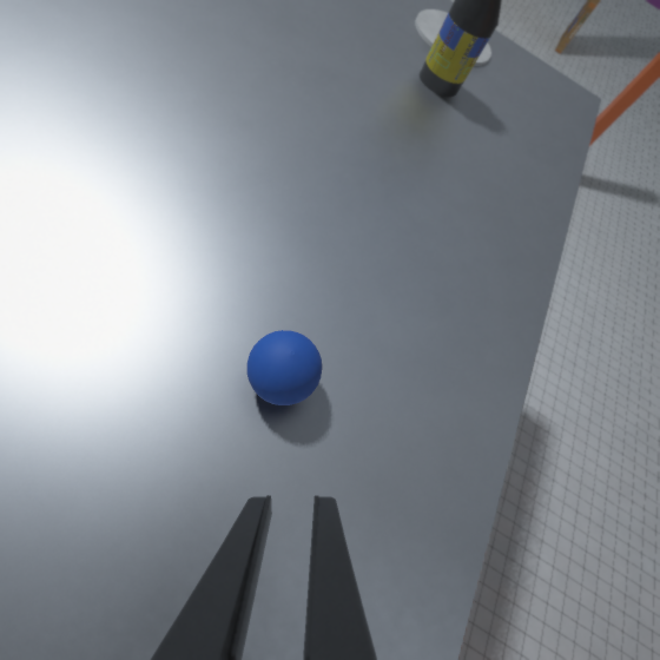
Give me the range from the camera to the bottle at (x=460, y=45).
37.6 cm.
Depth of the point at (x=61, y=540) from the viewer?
16.8 cm.
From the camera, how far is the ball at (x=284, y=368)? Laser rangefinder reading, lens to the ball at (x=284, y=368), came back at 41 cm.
41 cm.
